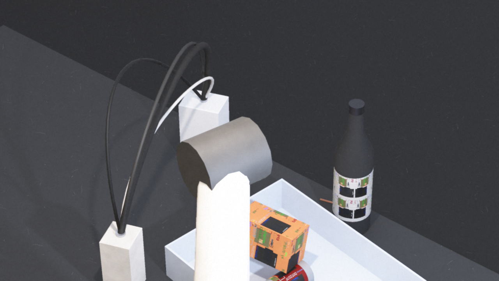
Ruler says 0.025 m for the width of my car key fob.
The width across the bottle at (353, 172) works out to 0.07 m.
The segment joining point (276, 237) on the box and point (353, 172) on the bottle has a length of 0.21 m.
